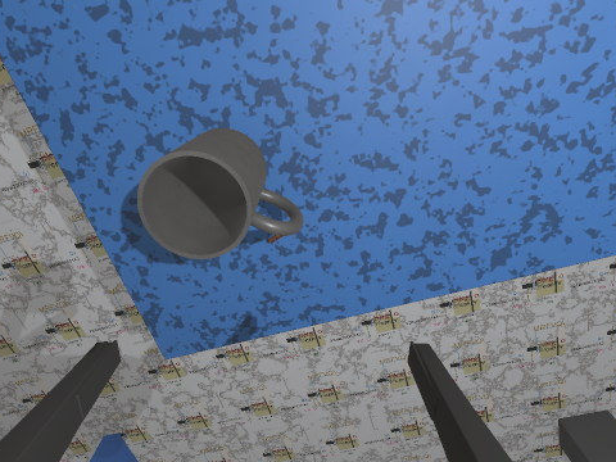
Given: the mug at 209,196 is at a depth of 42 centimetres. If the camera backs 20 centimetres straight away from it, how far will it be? 62 centimetres.
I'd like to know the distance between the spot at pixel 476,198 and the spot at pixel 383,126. 13.8 centimetres.
